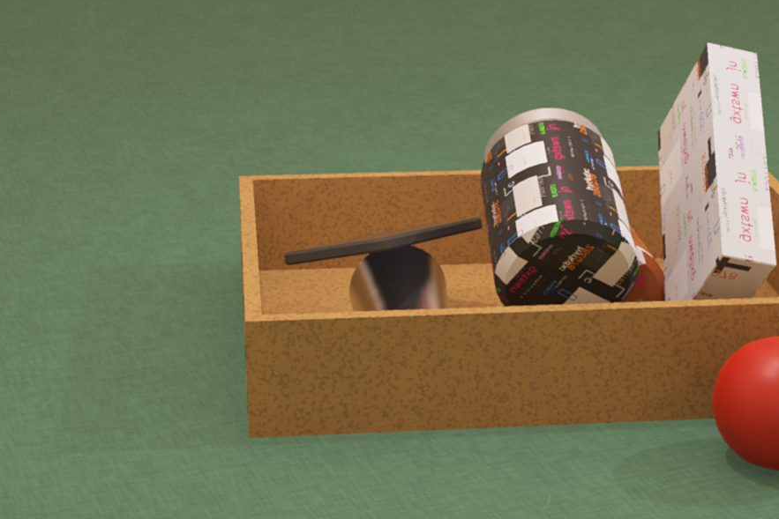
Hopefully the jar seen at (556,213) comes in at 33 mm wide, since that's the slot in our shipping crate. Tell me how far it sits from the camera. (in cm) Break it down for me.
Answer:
Real span ≈ 8.7 cm
Endpoints: (485, 218), (623, 199)
Apparent span = √((623 - 485)² + (218 - 199)²) = 139 px
Focal length ≈ 1730 px
Distance = focal length × real span / apparent span = 1730 × 8.7 / 139 = 108.3 cm
